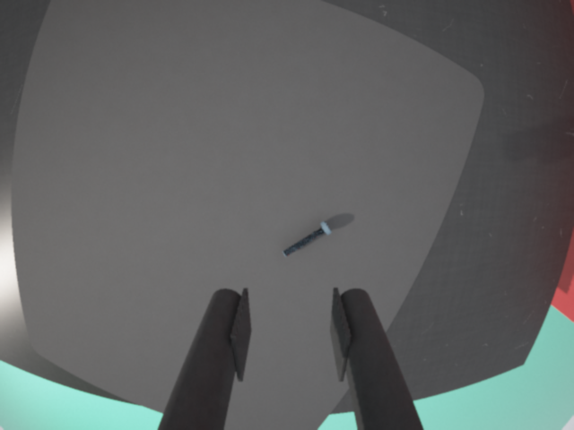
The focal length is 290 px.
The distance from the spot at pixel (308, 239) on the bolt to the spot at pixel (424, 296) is 4.6 inches.
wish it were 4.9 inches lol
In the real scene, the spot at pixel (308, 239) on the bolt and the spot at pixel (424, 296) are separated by 4.6 inches, point to point.
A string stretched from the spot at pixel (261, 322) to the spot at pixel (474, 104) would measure 9.4 inches.
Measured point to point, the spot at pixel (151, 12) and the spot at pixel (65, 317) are 11.3 inches apart.
